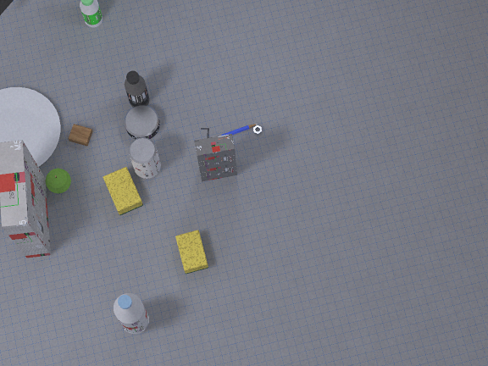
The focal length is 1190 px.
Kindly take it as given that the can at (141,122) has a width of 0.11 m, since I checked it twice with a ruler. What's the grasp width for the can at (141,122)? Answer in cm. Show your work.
True size = 11.0 cm (given)
So the width is 11.0 cm.
